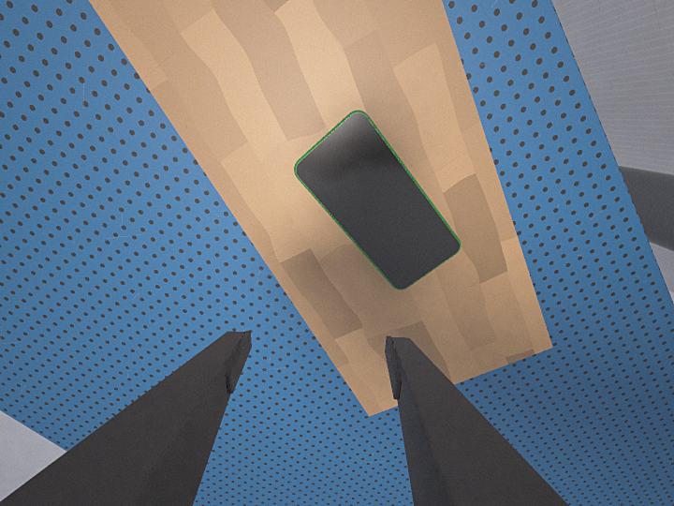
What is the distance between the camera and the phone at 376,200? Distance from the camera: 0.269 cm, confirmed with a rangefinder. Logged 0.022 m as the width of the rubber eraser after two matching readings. About 0.269 m, going by the photo. Is 0.269 cm a typo?
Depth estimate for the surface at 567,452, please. 0.408 m
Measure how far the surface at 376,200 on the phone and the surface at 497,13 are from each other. 0.156 m
